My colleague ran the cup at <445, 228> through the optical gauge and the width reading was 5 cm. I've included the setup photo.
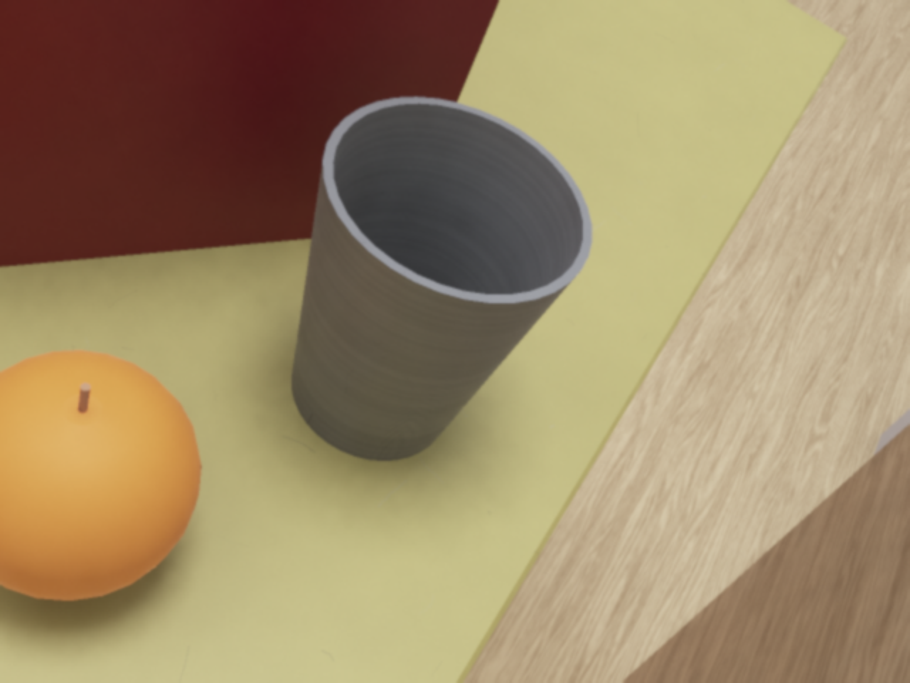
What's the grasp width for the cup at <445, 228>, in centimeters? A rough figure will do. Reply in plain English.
5 cm
